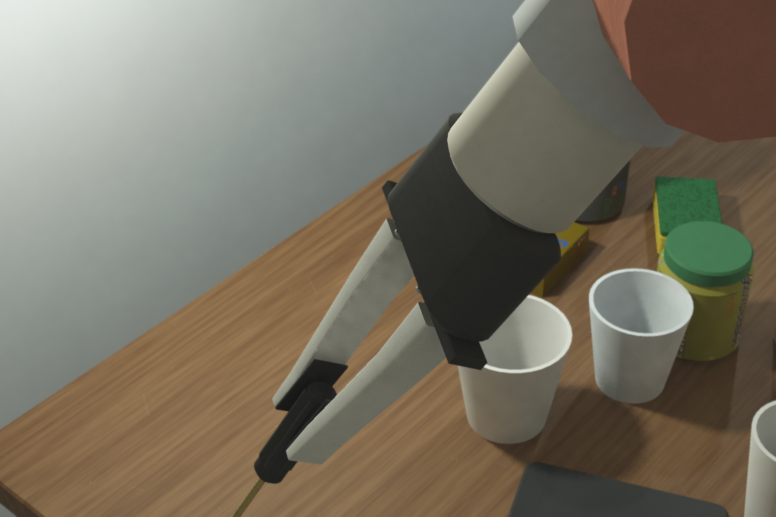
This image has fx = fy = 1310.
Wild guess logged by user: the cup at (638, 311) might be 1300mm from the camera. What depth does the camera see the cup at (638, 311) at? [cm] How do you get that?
Actual size ≈ 6.9 cm
Edges: (592, 336), (683, 336)
Apparent size = 683 - 592 = 91 px
Depth = focal length · actual size / apparent size = 1310 · 6.9 / 91 = 99.3 cm
